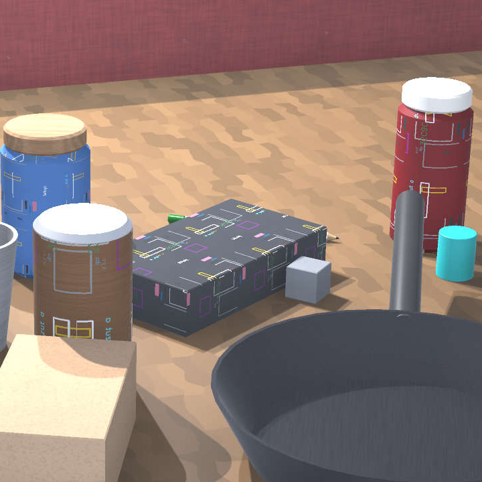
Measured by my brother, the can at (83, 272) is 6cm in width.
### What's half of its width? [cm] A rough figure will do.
3

